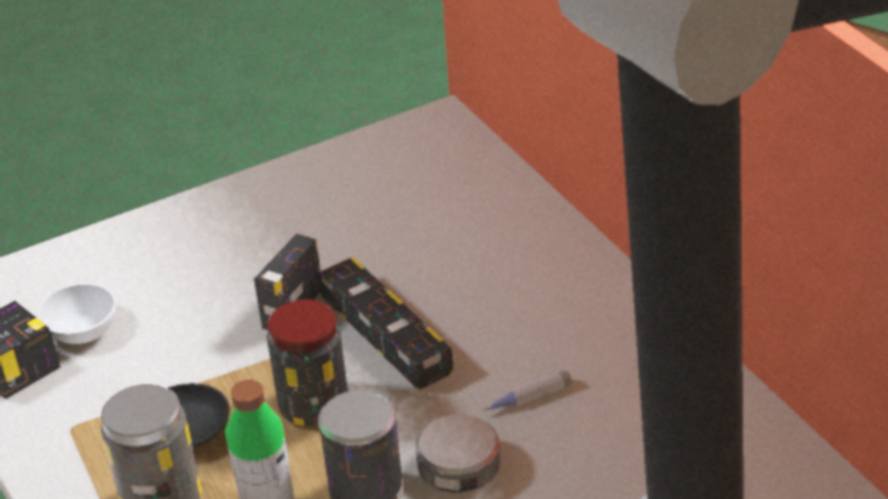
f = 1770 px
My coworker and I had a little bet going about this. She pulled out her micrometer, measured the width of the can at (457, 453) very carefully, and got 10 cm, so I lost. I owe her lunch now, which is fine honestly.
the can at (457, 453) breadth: 10 cm
